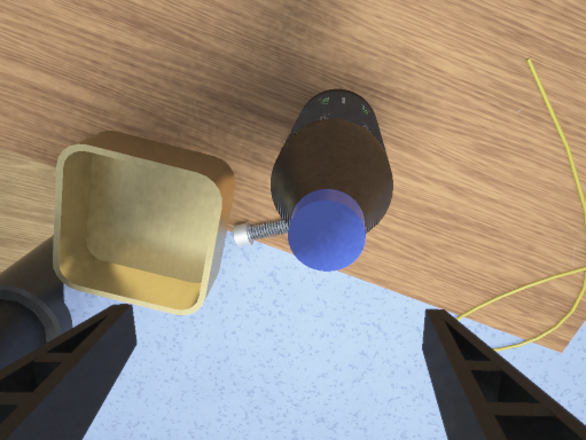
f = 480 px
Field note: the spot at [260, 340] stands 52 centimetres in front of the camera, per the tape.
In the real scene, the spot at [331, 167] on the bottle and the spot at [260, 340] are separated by 32.3 centimetres, point to point.
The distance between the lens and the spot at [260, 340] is 52 centimetres.
